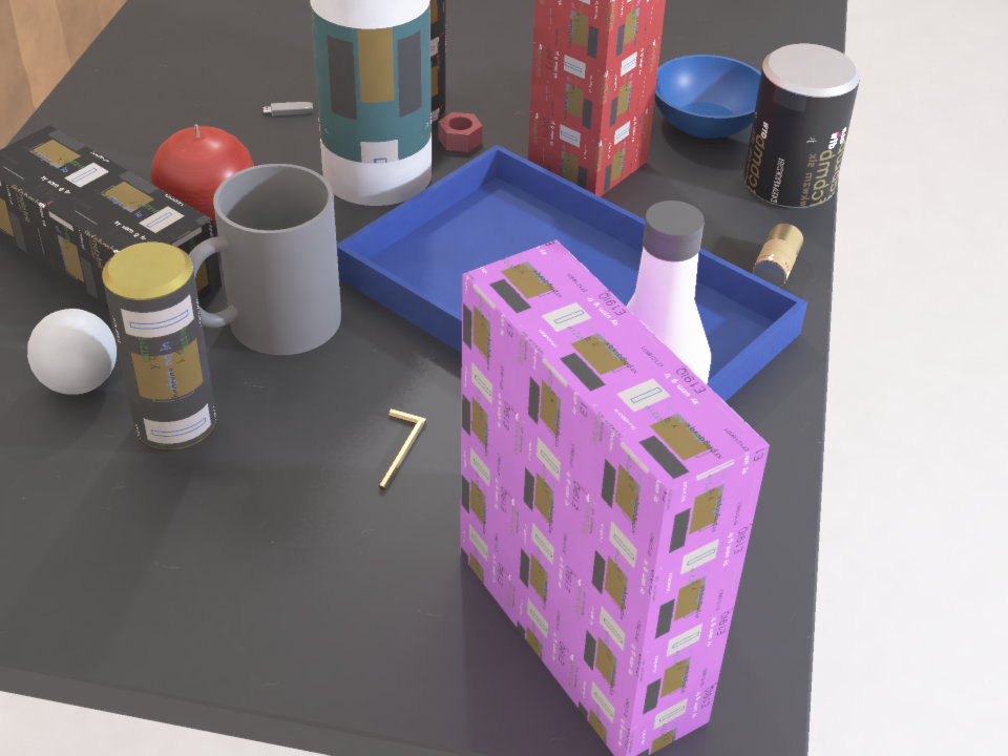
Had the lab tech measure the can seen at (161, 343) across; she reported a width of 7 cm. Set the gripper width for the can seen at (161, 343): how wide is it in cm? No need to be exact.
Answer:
7 cm
